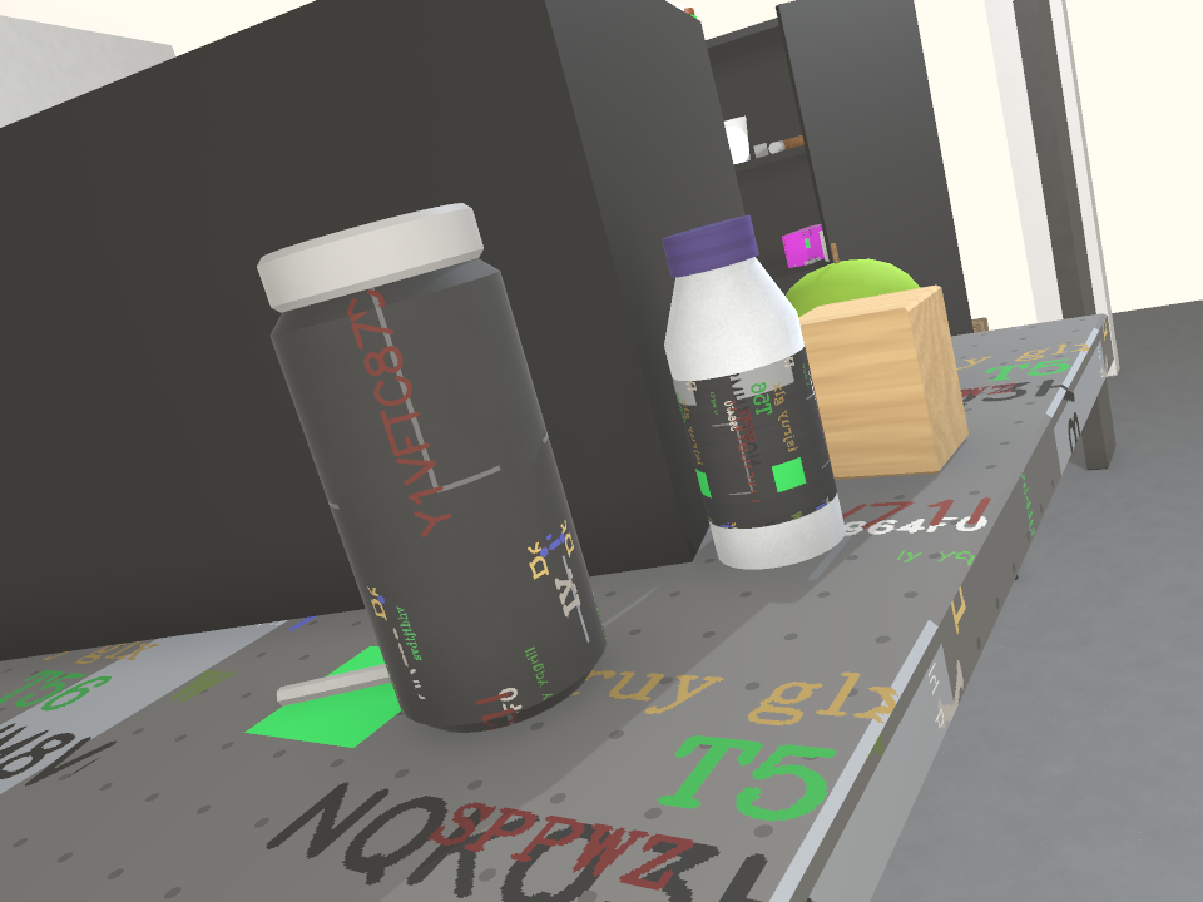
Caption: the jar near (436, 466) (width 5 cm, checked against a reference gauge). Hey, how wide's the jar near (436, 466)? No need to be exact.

5 cm, going by the figure you gave.

